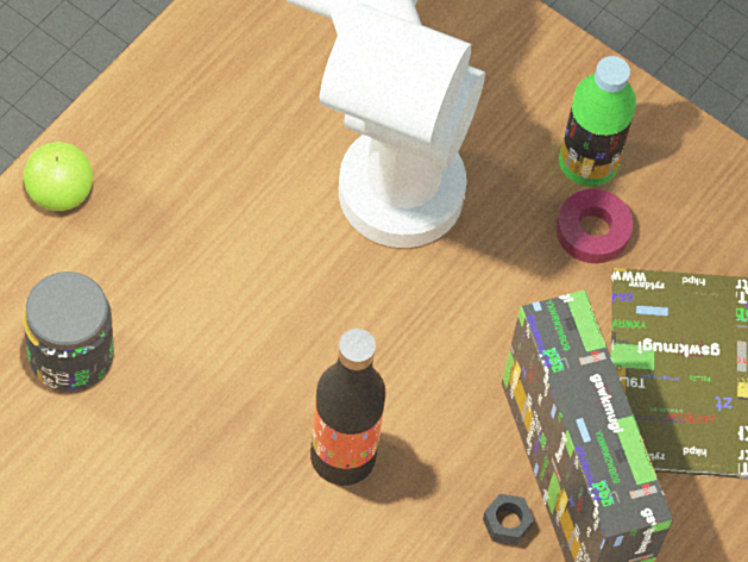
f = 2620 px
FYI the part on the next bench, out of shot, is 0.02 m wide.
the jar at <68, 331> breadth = 0.08 m
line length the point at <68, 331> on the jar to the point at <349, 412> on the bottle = 0.27 m
